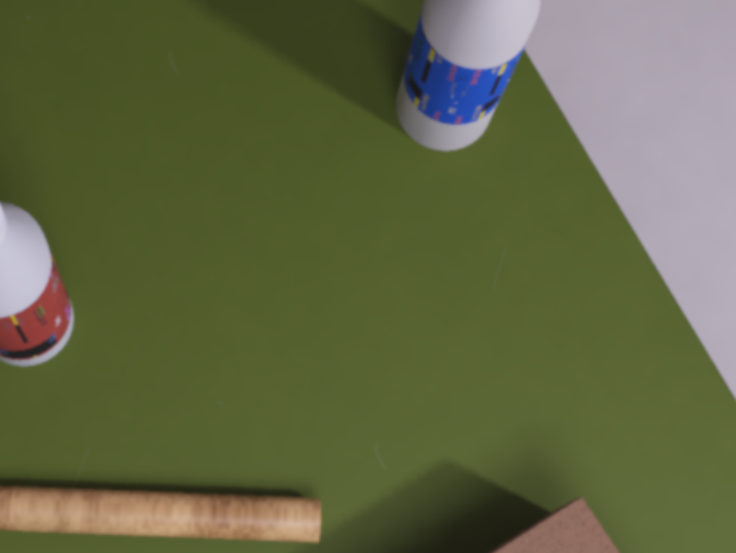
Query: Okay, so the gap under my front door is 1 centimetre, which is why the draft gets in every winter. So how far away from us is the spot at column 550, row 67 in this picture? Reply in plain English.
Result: It's 155.7 centimetres away.
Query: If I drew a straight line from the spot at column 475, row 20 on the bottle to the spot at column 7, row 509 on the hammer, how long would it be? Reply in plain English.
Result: Just about 36.6 centimetres.
